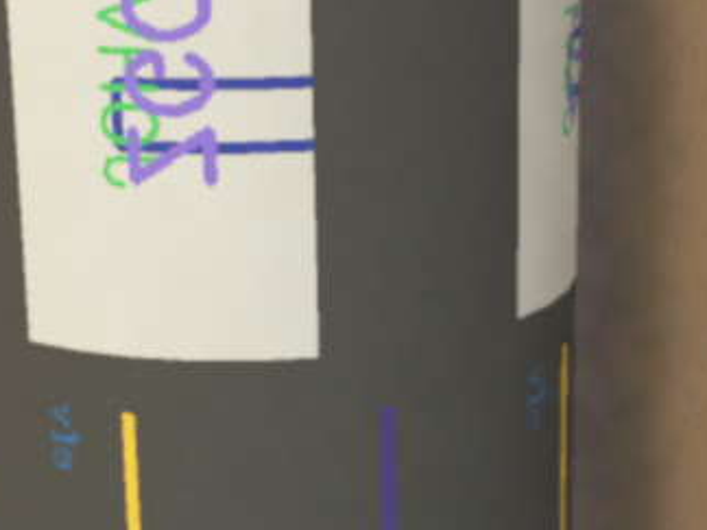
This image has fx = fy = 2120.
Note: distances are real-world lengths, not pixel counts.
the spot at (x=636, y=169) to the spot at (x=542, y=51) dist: 4 cm
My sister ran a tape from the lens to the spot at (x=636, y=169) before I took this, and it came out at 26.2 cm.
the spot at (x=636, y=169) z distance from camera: 26.2 cm
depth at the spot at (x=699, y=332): 24.9 cm
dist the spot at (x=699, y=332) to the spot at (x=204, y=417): 6.4 cm
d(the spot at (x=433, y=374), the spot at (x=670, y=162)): 4.8 cm
